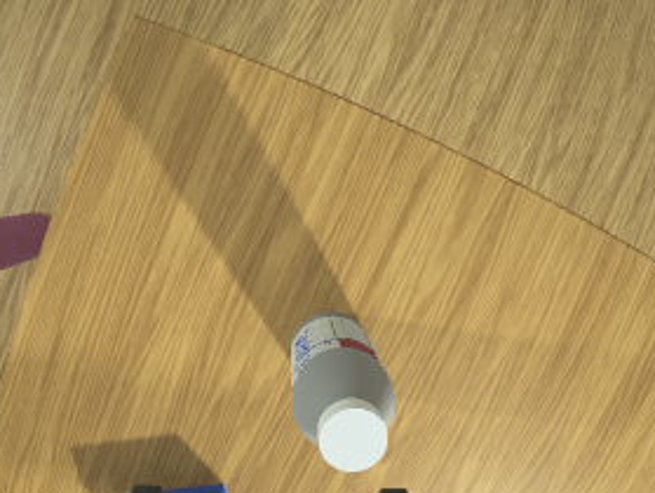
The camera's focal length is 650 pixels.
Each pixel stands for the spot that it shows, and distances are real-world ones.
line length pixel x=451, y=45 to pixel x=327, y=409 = 106.6 centimeters.
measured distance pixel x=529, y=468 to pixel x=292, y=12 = 98 centimeters.
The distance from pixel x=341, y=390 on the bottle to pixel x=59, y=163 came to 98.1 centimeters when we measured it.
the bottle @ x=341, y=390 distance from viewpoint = 27 centimeters.
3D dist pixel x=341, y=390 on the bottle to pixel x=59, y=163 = 98.1 centimeters.
